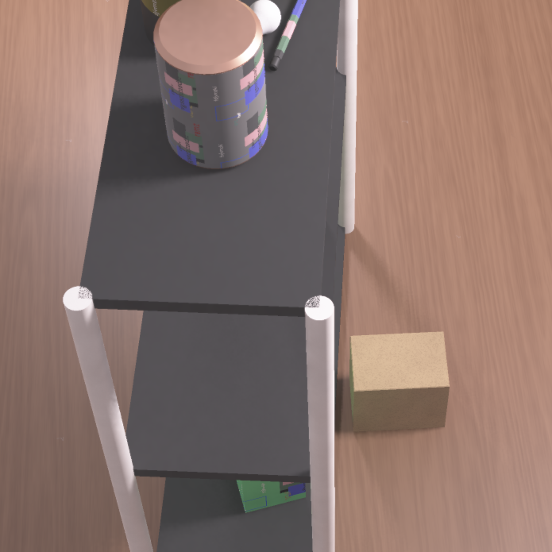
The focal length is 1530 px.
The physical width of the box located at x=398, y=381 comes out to 3.8 inches.
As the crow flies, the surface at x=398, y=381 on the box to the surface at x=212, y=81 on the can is 21.9 inches.
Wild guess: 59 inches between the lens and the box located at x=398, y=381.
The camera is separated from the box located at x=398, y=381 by 59.8 inches.
